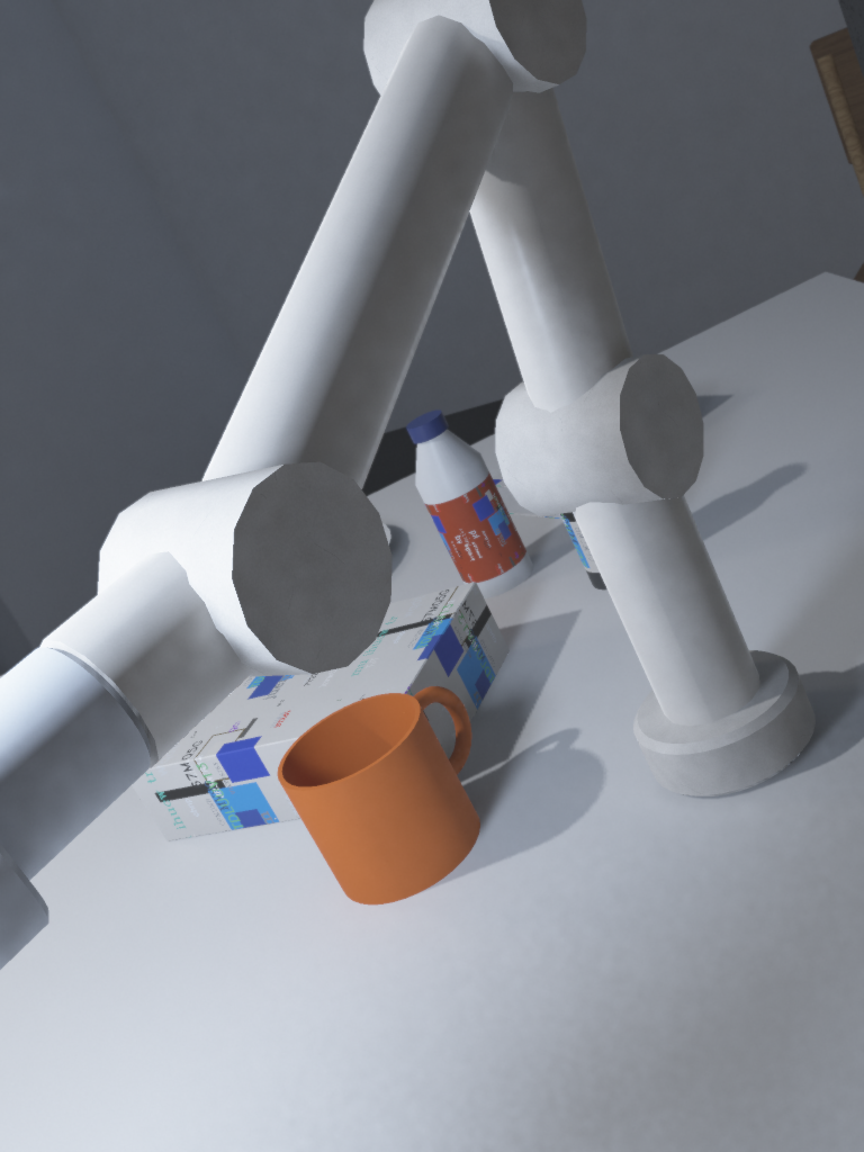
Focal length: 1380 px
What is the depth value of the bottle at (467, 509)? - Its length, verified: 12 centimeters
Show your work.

Physical span = 12.0 cm (as stated)
Opposite edges: (421, 415), (507, 591)
Span in the image = √((507 − 421)² + (591 − 415)²) = 196 px
Depth = focal length × physical span / span in the image = 1380 × 12.0 / 196 = 84.5 cm
